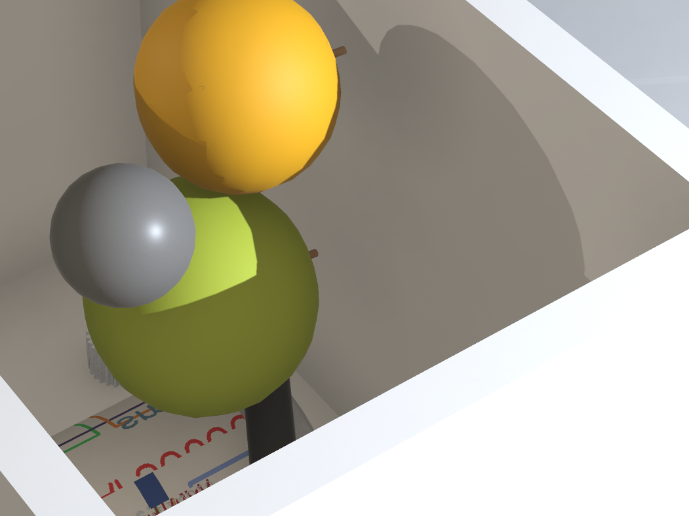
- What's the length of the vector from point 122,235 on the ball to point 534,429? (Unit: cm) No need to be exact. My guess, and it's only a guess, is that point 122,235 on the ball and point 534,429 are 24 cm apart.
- Roughly 13 cm.
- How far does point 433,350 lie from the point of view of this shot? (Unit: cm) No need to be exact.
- About 67 cm from the camera.
